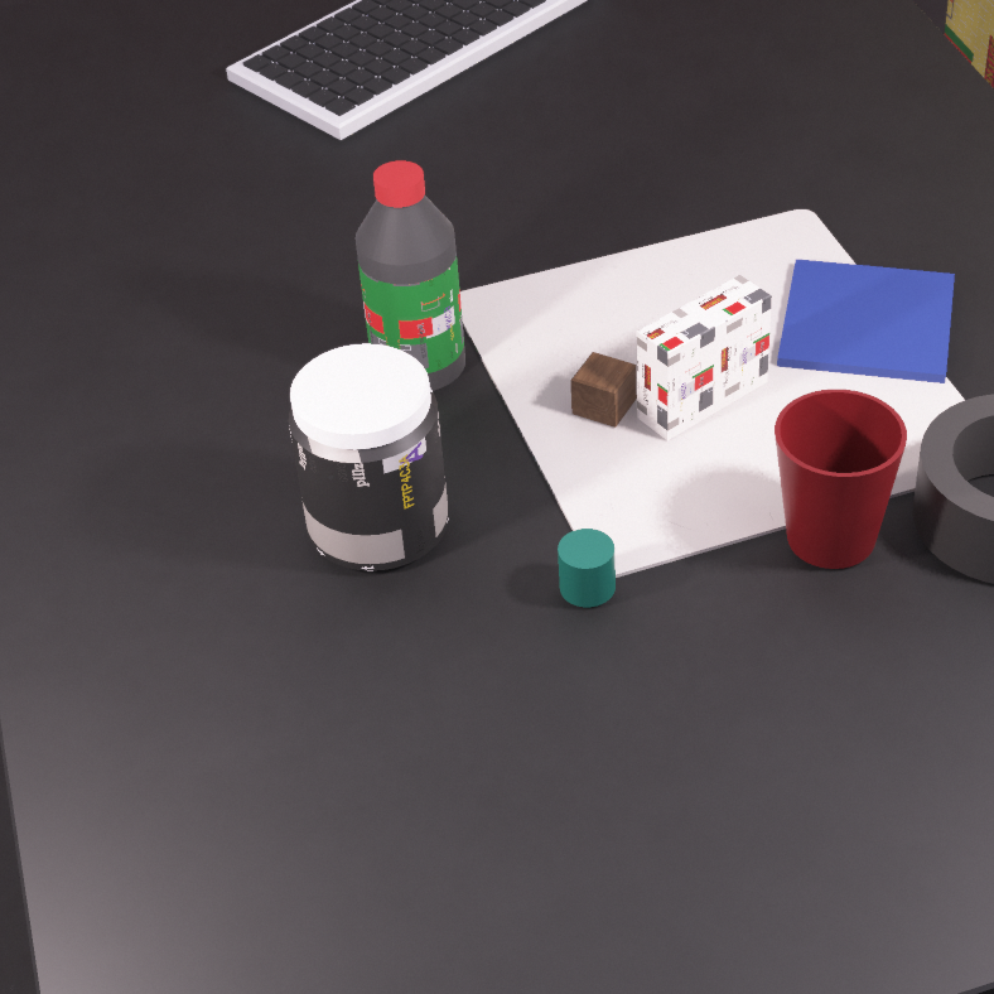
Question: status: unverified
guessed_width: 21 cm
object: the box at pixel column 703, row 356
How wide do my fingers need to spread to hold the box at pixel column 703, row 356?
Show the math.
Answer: Depth: about 118.1 cm
Opposite edges: (637, 394), (770, 316)
Size in pixels = sqrt((770 - 637)^2 + (394 - 316)^2) = 154 px
Focal length: about 1930 px
Actual size = depth * size in pixels / focal length = 118.1 * 154 / 1930 = 9.4 cm
